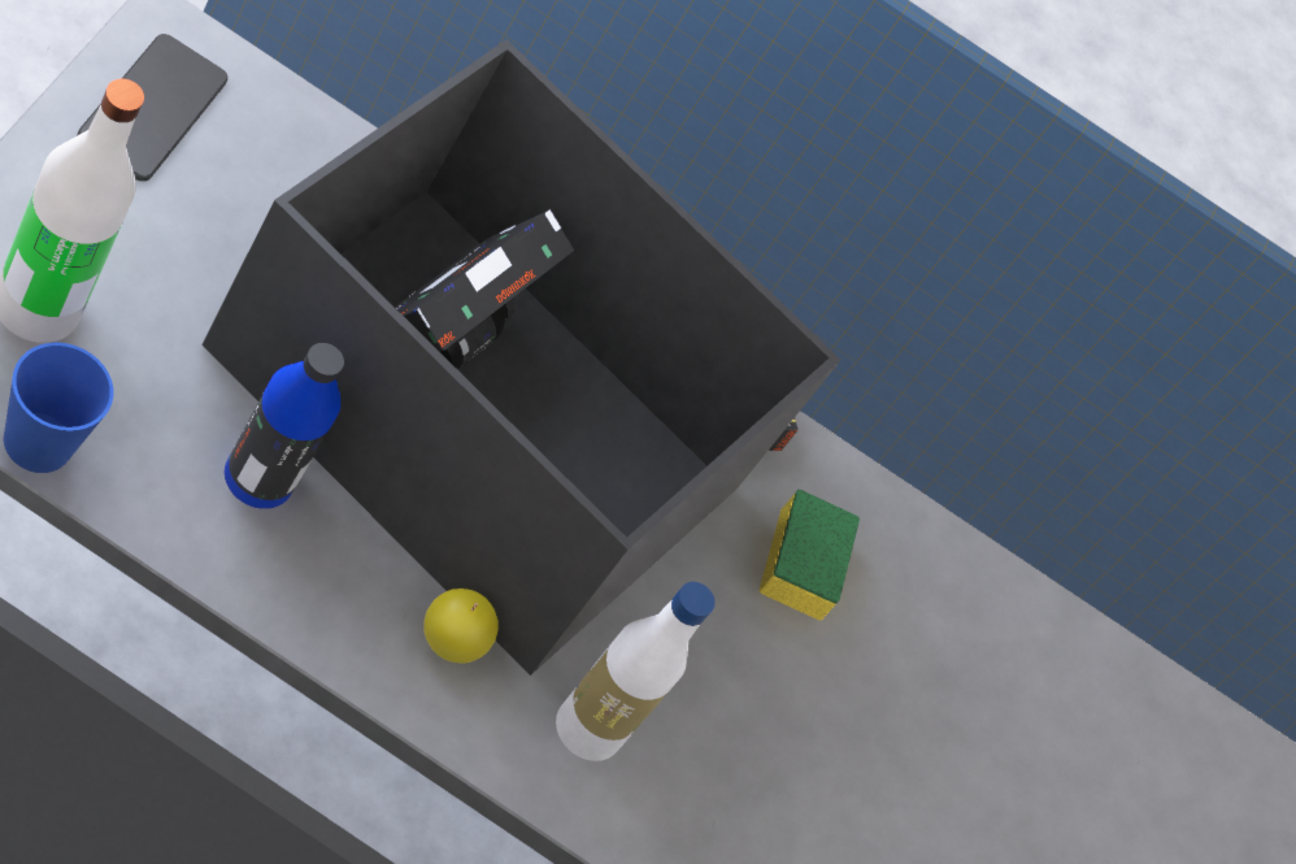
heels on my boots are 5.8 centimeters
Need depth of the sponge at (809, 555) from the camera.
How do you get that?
Actual size ≈ 10.3 cm
Endpoints: (795, 608), (824, 500)
Apparent size = sqrt((824 - 795)^2 + (608 - 500)^2) = 112 px
Focal length ≈ 3090 px
Depth = focal length * actual size / apparent size = 3090 * 10.3 / 112 = 284.2 cm
